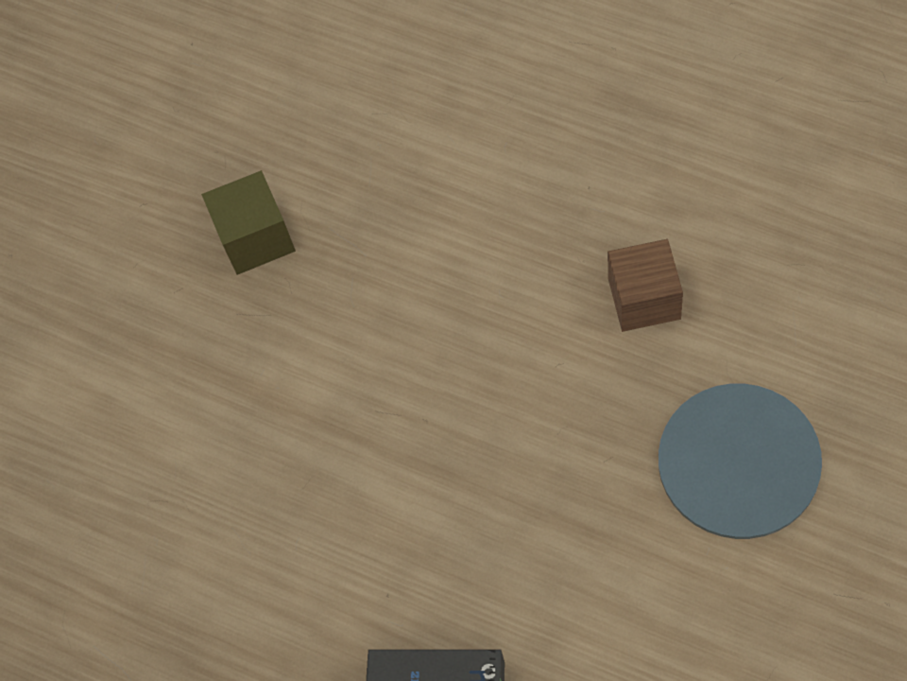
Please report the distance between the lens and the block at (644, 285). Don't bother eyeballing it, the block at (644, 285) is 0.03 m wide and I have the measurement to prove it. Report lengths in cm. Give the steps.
Physical size = 3.0 cm (from the question)
Edge pixels: (612, 292), (678, 278)
Apparent size = √((678 - 612)² + (292 - 278)²) = 67 px
Focal length ≈ 1590 px
Distance = focal length · physical size / apparent size = 1590 · 3.0 / 67 = 71.2 cm
